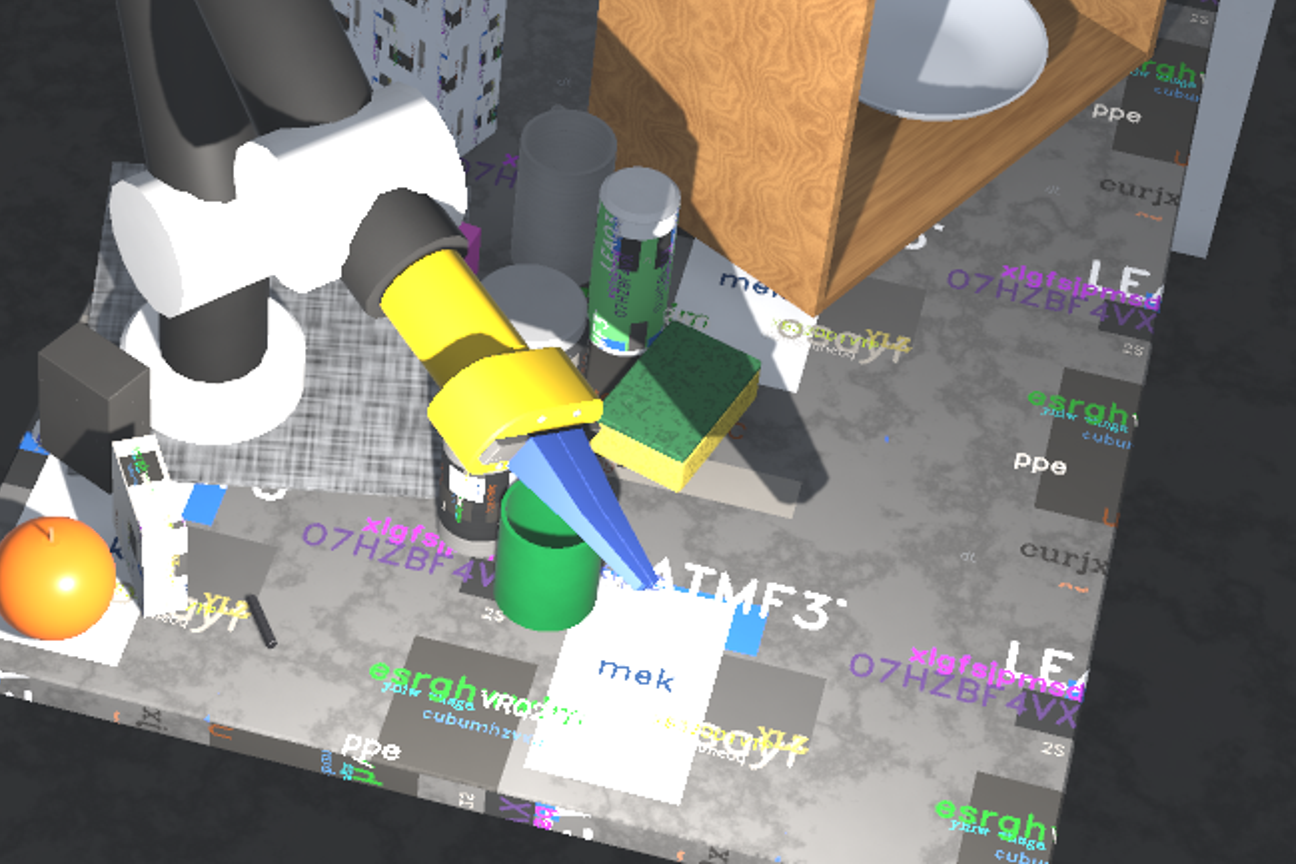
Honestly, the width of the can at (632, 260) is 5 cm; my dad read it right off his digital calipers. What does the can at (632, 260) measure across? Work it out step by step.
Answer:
True size = 5.0 cm (your figure)
Answer: 5.0 cm
